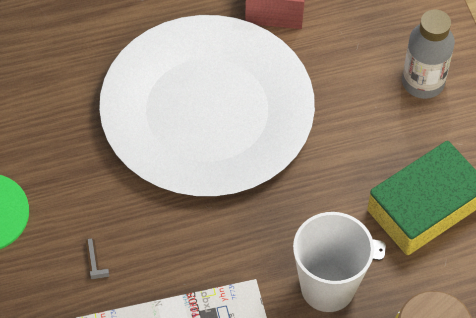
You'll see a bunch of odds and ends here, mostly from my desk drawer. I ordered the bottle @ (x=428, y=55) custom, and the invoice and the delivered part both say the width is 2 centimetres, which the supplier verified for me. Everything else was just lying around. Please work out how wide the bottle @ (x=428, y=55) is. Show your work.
Physical size ≈ 2.0 cm (given)
Answer: 2.0 cm
